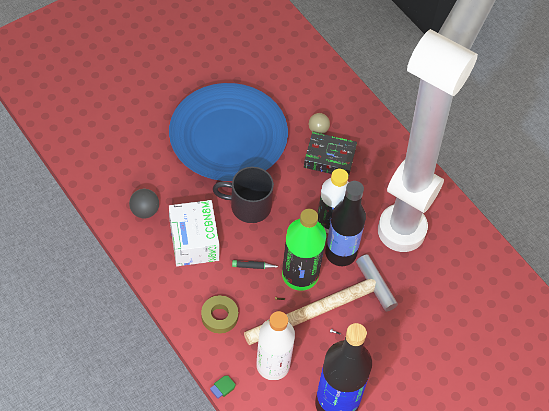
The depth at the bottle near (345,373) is 1.73 m.
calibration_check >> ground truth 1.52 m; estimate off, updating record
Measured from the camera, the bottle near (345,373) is 1.52 m away.
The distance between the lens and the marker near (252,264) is 1.79 m.
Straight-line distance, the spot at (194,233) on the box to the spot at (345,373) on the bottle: 0.38 m.
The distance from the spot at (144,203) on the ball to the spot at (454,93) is 0.62 m.
